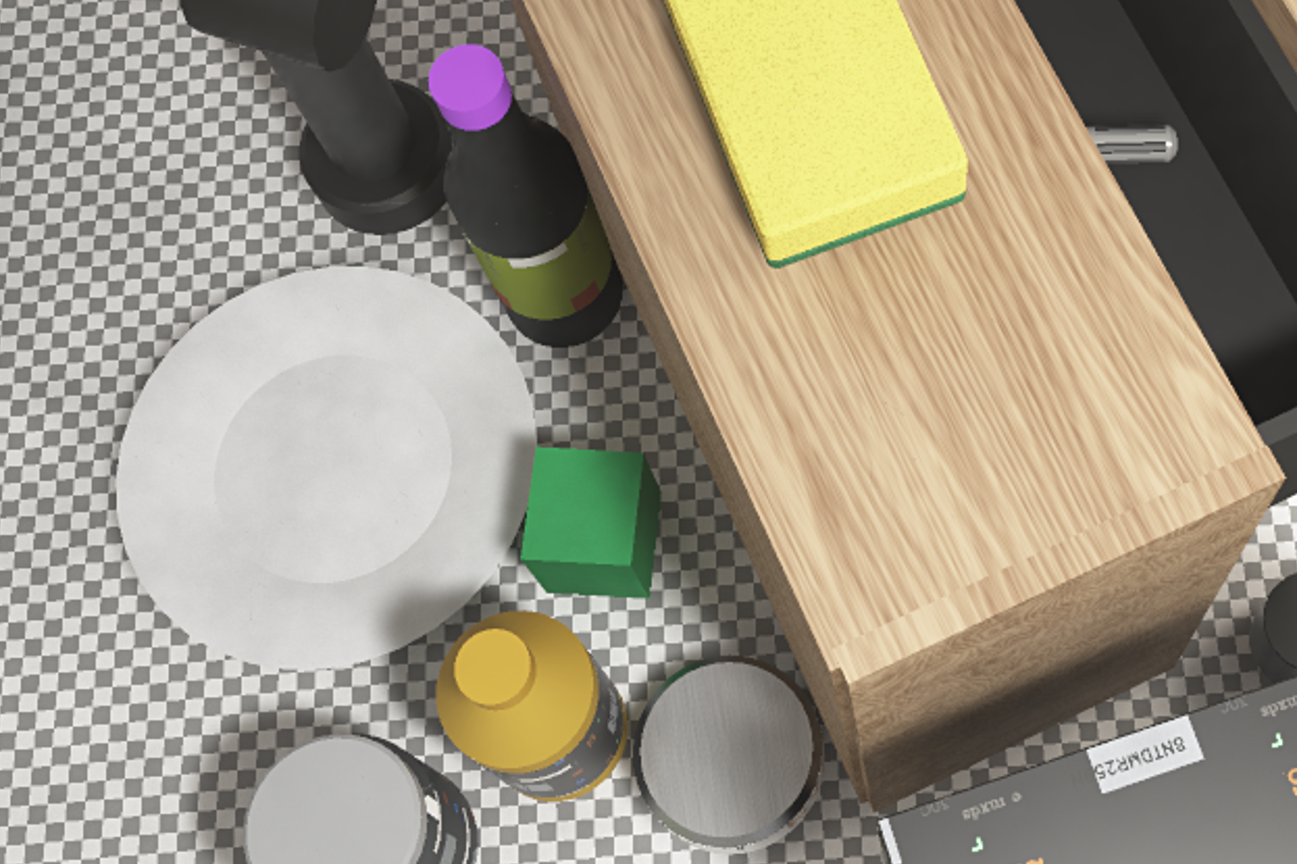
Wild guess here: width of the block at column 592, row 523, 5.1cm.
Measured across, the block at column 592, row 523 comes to 5.8cm.
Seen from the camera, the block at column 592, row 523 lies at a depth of 89.6cm.
